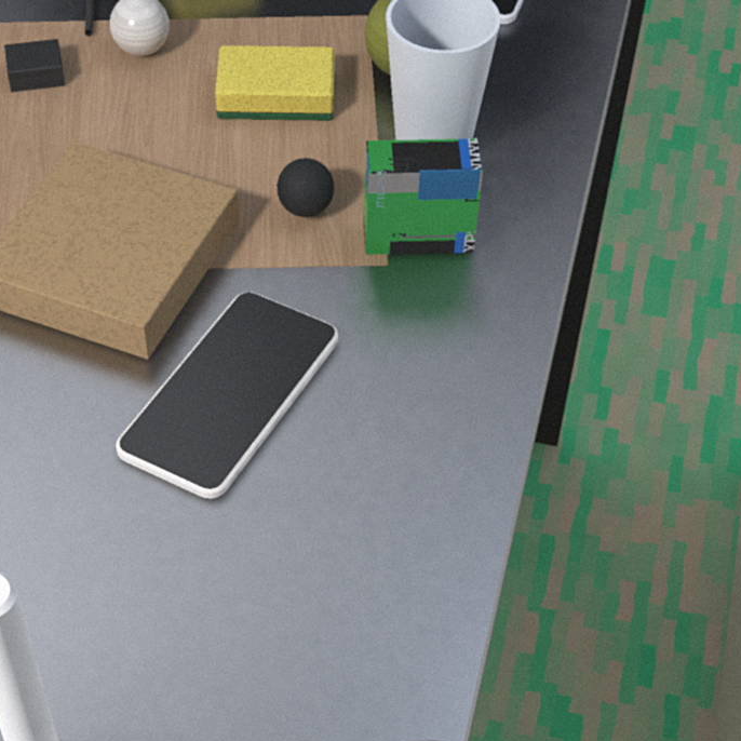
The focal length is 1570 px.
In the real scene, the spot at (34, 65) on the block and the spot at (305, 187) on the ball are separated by 25.1 centimetres, point to point.
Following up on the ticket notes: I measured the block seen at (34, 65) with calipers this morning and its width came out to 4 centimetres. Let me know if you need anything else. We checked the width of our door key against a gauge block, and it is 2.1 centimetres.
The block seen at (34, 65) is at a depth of 117.1 centimetres.
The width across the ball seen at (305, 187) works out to 3.9 centimetres.
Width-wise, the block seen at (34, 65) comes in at 4 centimetres.
